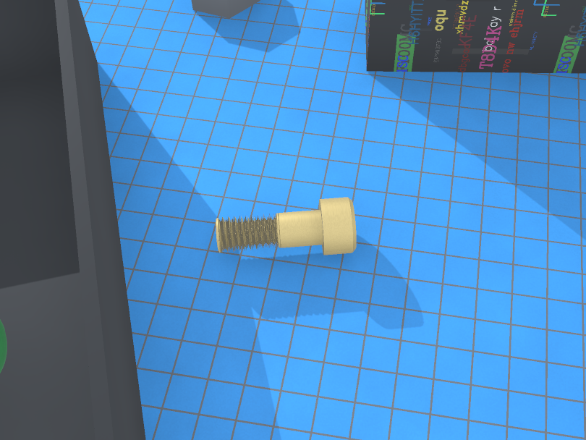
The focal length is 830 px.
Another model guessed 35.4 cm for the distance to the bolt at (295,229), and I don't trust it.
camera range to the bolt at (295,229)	35.9 cm
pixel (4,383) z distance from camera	33.9 cm
